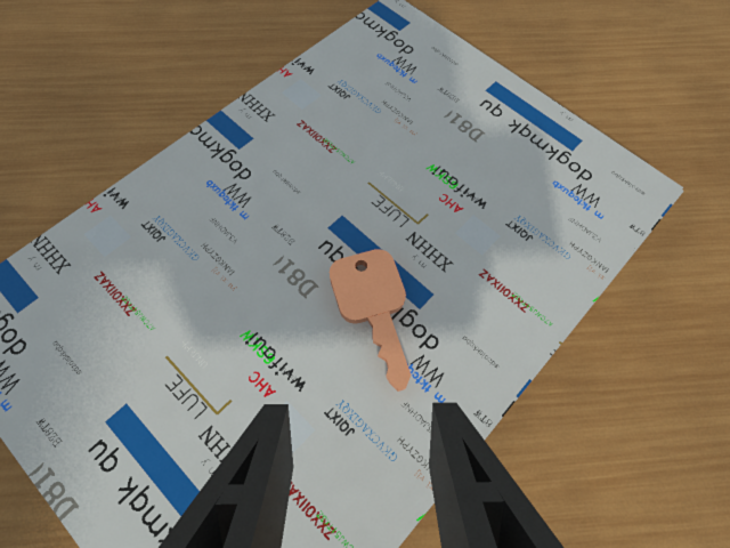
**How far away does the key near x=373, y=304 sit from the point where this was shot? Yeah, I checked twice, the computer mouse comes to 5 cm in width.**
Around 14.3 cm.

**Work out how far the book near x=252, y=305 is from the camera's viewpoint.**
Around 14.5 cm.

